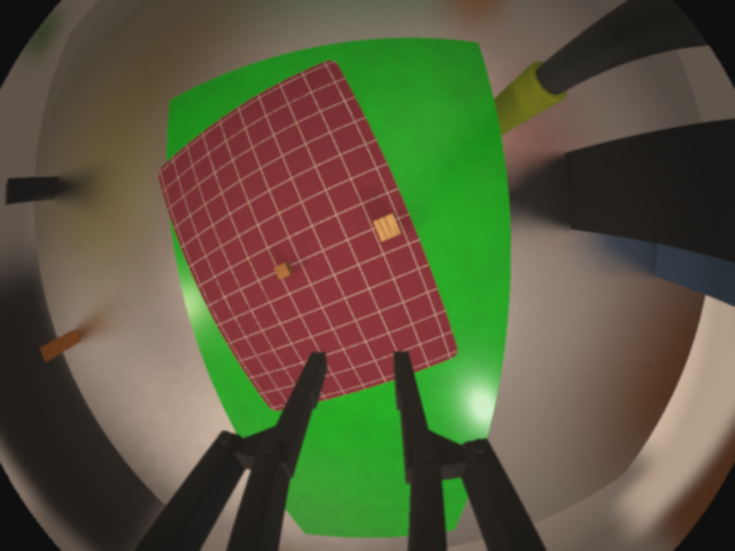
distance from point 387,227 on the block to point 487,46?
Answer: 1496 mm.
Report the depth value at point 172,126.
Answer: 350 mm.
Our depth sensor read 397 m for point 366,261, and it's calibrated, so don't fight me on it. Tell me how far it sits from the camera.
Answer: I think there's been a mix-up: it looks like 397 mm, not 397 m.
